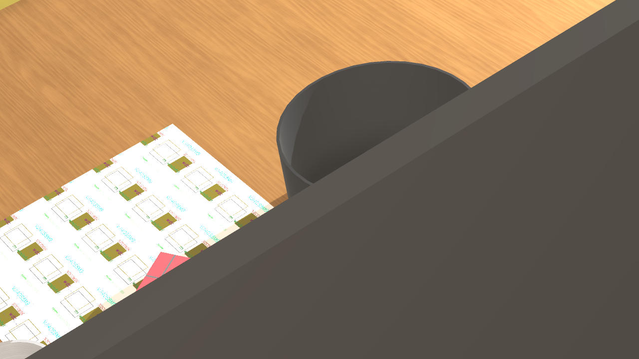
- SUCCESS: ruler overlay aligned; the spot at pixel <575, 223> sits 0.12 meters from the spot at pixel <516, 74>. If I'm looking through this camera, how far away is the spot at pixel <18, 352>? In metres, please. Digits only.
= 1.17
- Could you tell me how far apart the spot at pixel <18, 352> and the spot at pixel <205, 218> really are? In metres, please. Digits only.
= 0.29
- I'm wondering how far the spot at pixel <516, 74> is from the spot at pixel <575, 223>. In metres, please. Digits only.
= 0.12
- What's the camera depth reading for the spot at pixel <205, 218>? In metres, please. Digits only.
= 1.41
